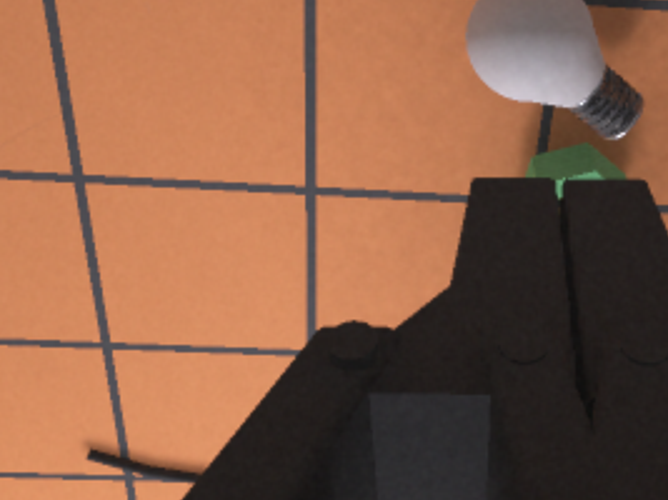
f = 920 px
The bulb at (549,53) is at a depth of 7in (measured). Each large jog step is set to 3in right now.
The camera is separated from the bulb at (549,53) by 7in.
